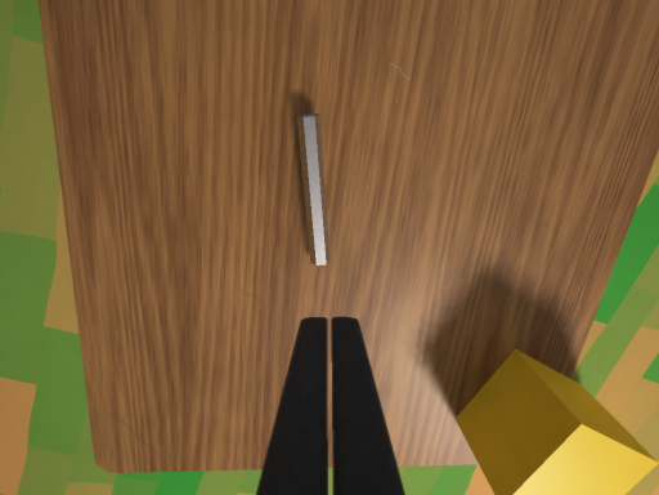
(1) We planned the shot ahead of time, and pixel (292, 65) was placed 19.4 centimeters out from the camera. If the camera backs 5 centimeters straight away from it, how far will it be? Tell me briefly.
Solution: Going by the figure you gave, it's 24.4 centimeters.
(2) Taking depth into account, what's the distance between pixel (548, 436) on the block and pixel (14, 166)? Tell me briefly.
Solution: Straight line: 29.6 centimeters.
